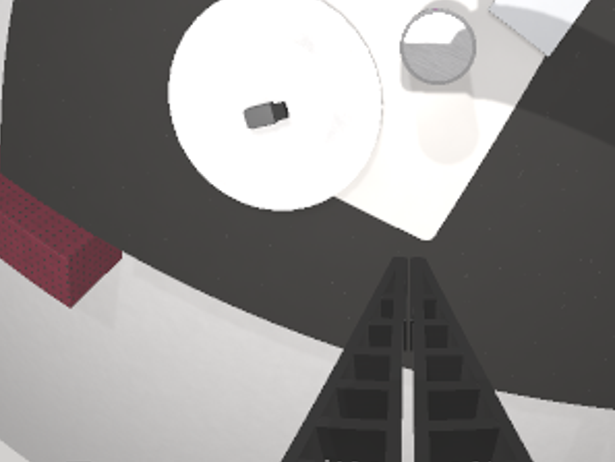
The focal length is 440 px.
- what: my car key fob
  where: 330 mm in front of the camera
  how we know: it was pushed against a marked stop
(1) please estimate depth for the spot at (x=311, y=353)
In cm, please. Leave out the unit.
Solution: 161.6
